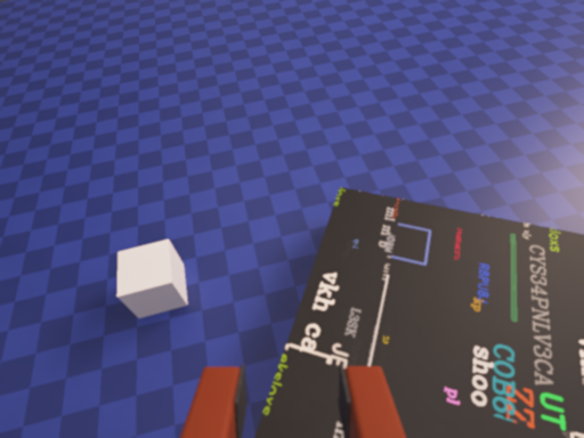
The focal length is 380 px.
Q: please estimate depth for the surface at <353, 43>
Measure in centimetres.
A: 40 cm.
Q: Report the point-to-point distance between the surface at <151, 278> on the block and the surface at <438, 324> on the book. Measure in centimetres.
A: 15.1 cm.
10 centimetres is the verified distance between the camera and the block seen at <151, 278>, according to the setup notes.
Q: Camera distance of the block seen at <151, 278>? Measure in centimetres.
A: 10 cm.
